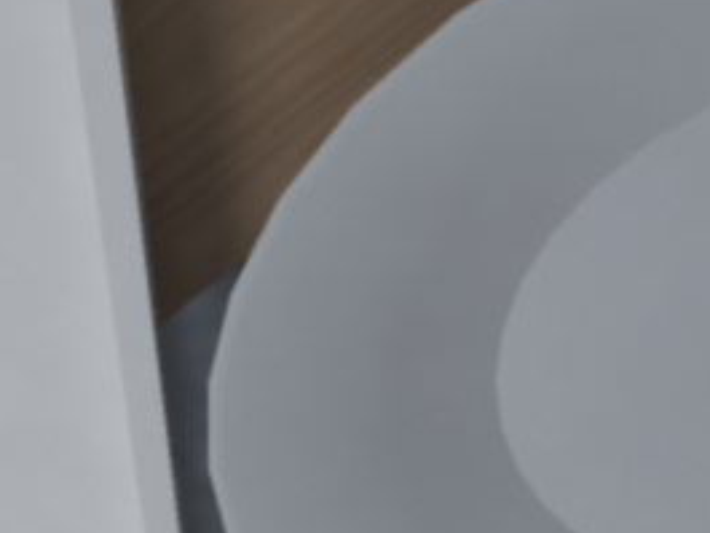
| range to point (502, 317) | 391mm |
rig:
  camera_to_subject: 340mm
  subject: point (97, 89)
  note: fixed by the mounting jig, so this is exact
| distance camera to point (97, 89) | 340mm |
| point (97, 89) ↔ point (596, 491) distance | 151mm |
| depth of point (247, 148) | 366mm |
